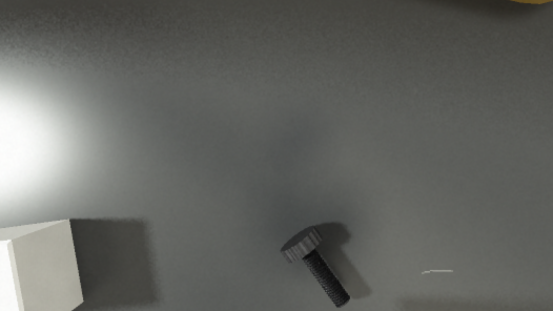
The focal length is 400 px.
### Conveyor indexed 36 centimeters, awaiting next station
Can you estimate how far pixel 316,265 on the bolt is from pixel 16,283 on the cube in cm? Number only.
11.8

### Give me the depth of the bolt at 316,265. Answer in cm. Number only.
17.6

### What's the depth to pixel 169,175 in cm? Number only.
19.1

